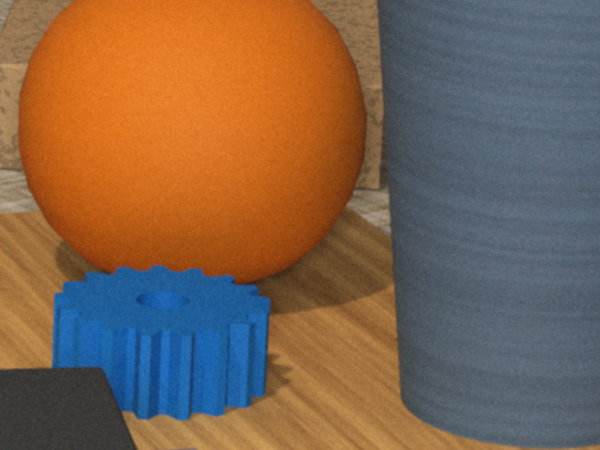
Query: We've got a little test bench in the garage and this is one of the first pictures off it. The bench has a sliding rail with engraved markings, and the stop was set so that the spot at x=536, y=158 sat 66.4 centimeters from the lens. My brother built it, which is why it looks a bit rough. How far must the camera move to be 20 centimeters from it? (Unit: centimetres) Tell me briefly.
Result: That would be 46.4 centimeters.
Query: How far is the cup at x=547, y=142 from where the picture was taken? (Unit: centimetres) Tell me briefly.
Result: The camera is 66.3 centimeters from the cup at x=547, y=142.
